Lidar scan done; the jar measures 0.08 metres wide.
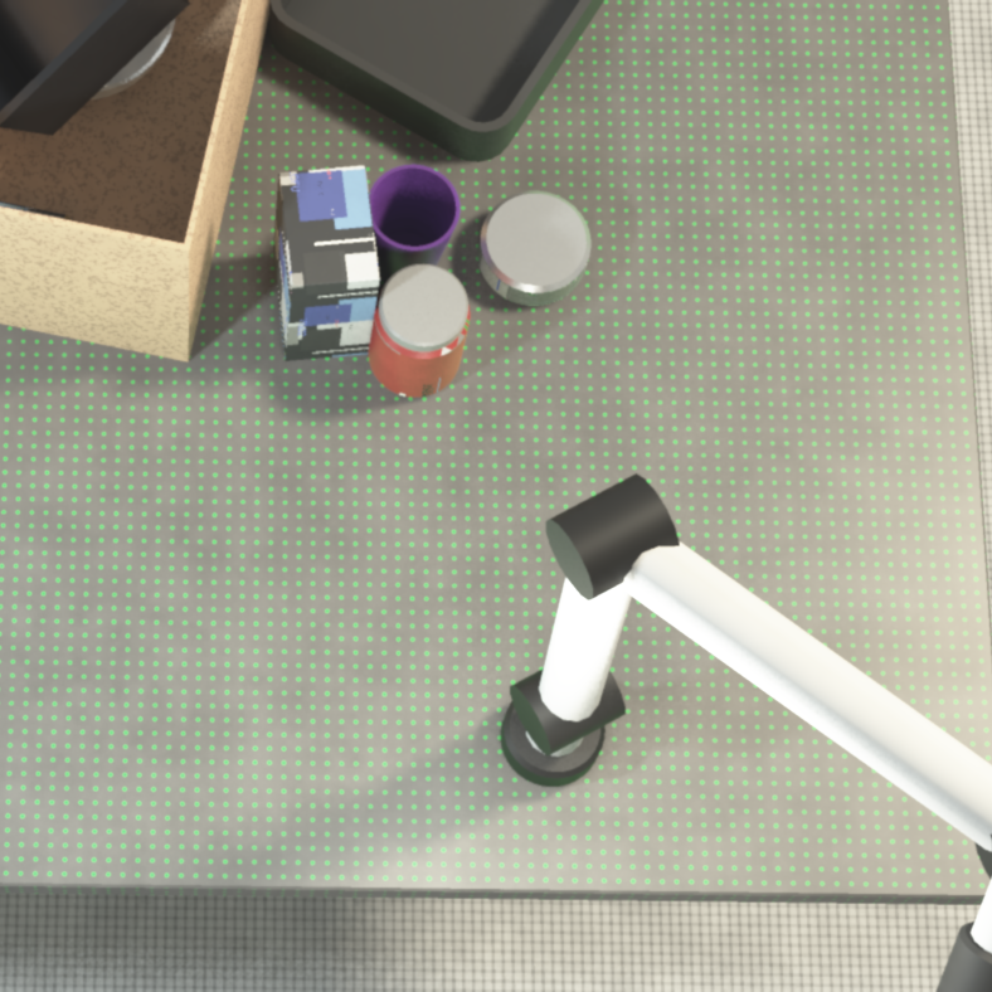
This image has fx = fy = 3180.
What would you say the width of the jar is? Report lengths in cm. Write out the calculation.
Physical span ≈ 8.0 cm (your figure)
So the width is 8.0 cm.
